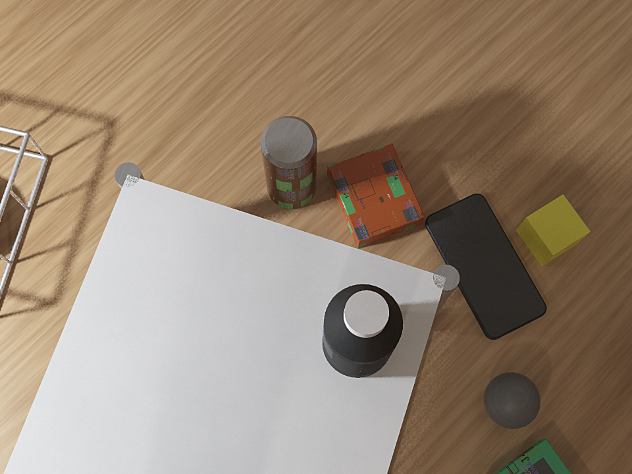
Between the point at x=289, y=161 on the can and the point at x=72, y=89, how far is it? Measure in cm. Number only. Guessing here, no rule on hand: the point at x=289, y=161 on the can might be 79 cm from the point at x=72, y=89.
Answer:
30.9
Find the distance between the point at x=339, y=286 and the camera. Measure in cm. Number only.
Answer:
74.7
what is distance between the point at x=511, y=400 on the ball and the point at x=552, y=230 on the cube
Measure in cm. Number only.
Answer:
18
